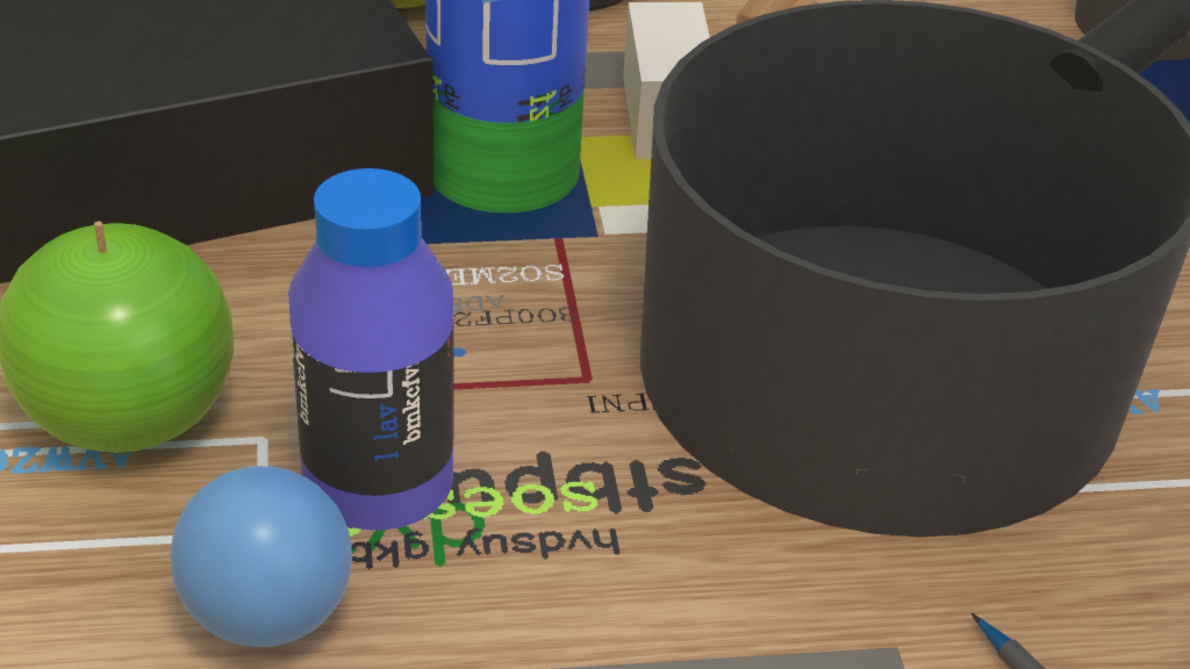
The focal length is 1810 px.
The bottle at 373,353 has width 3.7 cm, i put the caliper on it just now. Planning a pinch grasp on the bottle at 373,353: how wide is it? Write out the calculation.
Physical size ≈ 3.7 cm (as stated)
There's nothing to calculate: the width is 3.7 cm.
